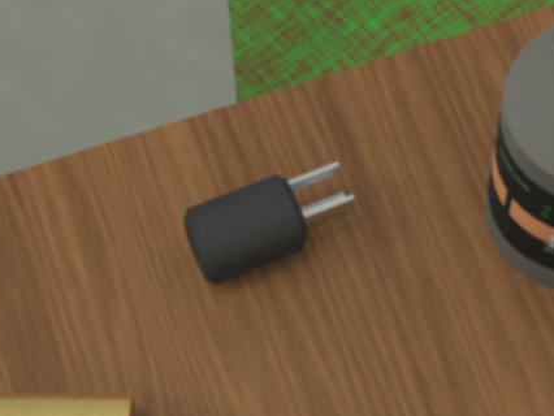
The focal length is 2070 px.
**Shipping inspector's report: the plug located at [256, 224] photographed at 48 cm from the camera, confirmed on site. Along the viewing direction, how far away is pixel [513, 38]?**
Roughly 52 cm

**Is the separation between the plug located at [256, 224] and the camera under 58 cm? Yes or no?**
Yes

